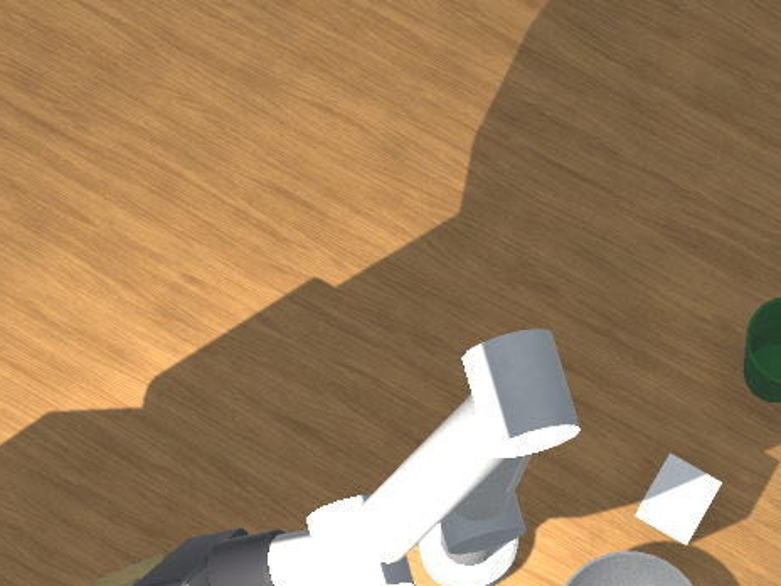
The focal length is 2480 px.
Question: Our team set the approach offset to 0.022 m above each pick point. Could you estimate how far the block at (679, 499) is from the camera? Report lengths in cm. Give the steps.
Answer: Physical size ≈ 5.3 cm
Edge pixels: (652, 484), (703, 513)
Apparent size = √((703 - 652)² + (513 - 484)²) = 59 px
Distance = focal length · physical size / apparent size = 2480 · 5.3 / 59 = 222.8 cm
